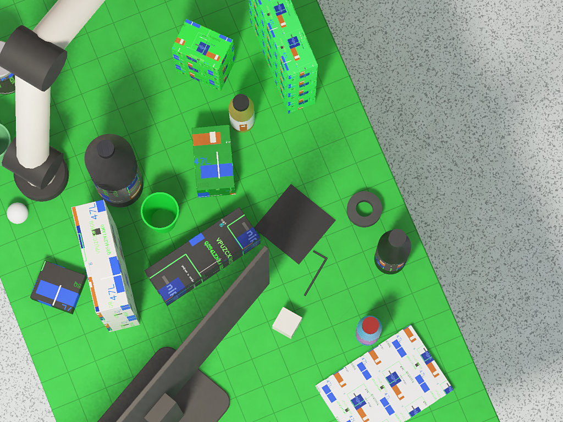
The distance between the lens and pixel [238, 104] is 3.44 metres.
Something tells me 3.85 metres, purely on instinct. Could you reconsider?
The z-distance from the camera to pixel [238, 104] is 3.44 metres.
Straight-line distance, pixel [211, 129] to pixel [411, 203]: 0.85 metres.
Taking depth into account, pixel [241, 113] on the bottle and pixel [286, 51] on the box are 0.19 metres apart.
